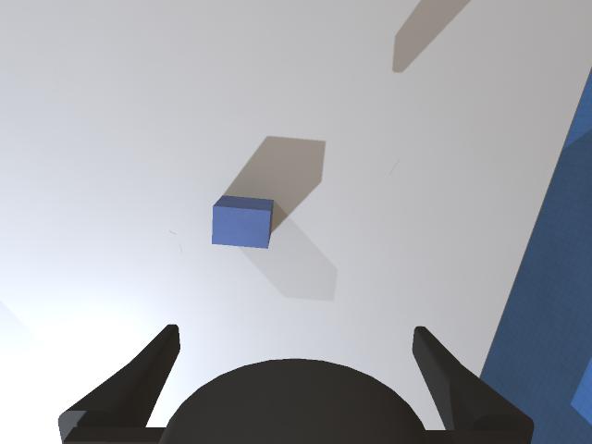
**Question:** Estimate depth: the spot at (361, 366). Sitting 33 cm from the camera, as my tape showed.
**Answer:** 33 cm

